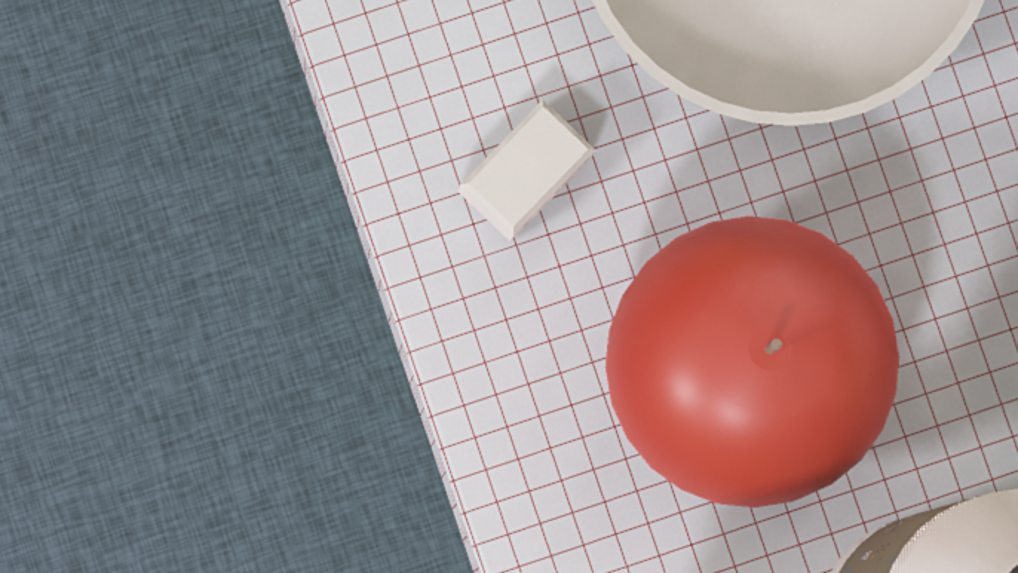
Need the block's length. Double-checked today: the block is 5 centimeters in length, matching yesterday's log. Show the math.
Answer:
Physical size ~ 5.0 cm (as stated)
Answer: 5.0 cm
